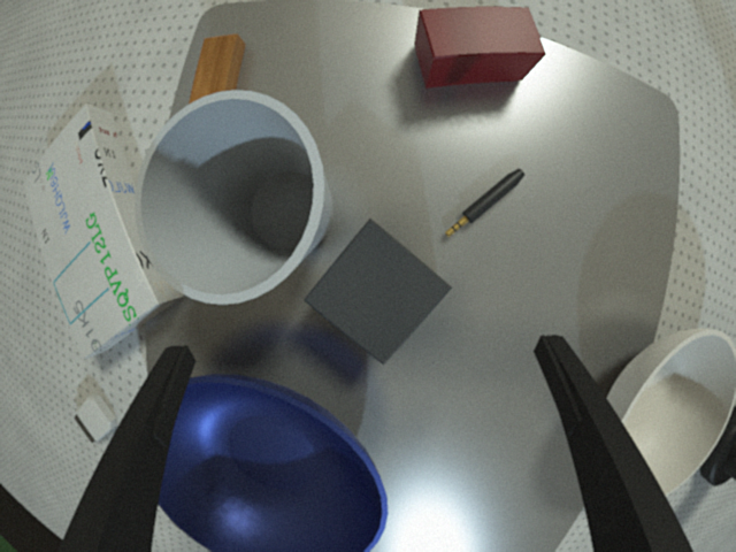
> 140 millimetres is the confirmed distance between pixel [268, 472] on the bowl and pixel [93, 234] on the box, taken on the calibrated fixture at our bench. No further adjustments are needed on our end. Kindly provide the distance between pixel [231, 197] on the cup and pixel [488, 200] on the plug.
96 millimetres
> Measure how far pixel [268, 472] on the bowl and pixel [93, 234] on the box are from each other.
140 millimetres
